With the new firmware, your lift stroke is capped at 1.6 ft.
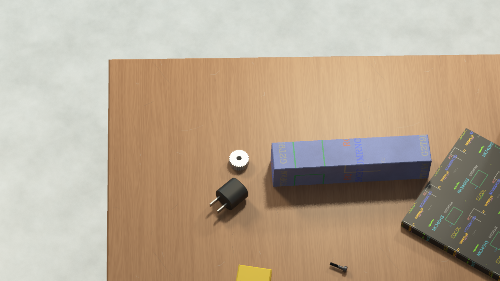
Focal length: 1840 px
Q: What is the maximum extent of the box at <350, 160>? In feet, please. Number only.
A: 0.6
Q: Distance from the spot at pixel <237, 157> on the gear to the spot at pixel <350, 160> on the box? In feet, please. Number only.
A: 0.5
